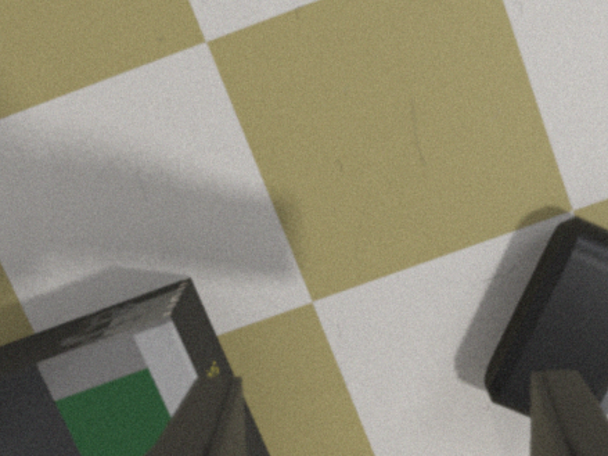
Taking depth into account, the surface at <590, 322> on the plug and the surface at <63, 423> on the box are 10.5 centimeters apart.
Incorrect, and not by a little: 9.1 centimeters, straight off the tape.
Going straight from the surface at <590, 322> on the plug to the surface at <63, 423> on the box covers 9.1 centimeters.
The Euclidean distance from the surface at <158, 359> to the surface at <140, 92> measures 4.7 centimeters.
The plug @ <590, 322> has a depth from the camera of 19.8 centimeters.
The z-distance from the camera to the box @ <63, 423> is 19.9 centimeters.
